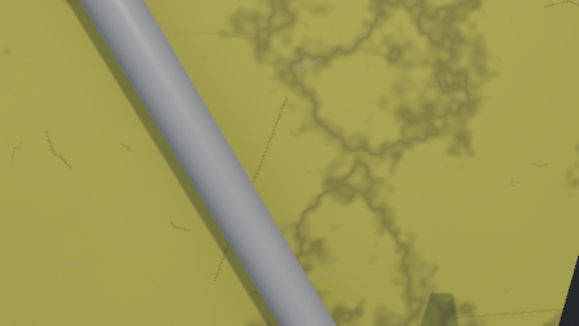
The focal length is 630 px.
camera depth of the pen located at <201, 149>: 12 cm
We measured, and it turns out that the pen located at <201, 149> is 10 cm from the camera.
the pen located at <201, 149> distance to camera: 10 cm
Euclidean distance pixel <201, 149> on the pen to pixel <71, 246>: 3 cm
